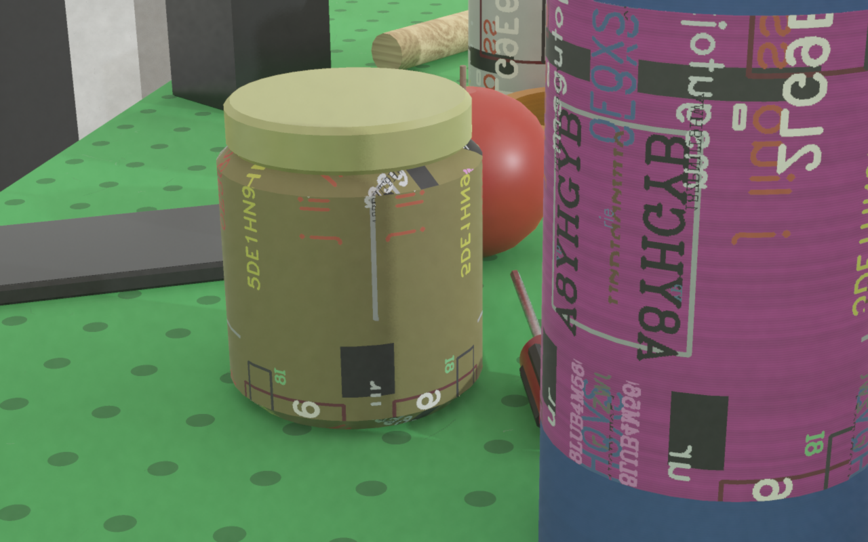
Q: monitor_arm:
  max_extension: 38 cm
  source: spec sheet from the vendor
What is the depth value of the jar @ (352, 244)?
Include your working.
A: Physical size ≈ 8.2 cm
Edges: (222, 248), (481, 248)
Apparent size = 481 - 222 = 259 px
Focal length ≈ 1490 px
Distance from the camera = focal length × physical size / apparent size = 1490 × 8.2 / 259 = 47.2 cm
